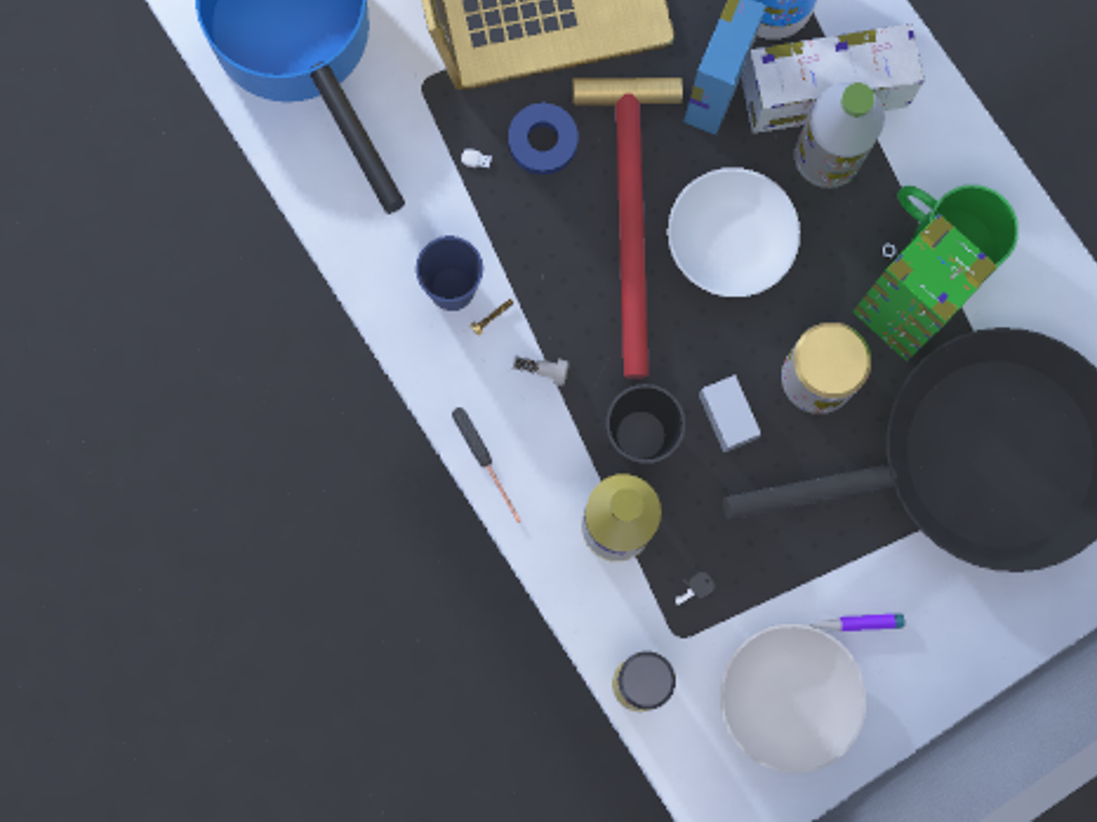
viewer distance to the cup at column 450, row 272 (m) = 2.3
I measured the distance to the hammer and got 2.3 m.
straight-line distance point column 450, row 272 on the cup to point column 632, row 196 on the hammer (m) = 0.2
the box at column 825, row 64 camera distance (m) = 2.3
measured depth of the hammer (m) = 2.3
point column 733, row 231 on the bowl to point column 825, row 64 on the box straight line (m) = 0.2
